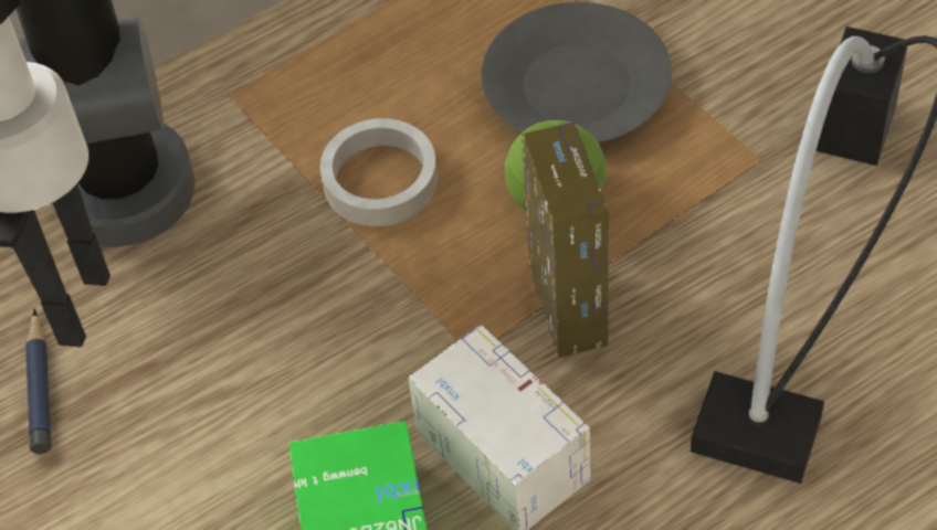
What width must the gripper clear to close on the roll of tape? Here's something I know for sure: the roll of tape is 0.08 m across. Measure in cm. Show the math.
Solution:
Actual size ≈ 8.0 cm (from the question)
So the width is 8.0 cm.
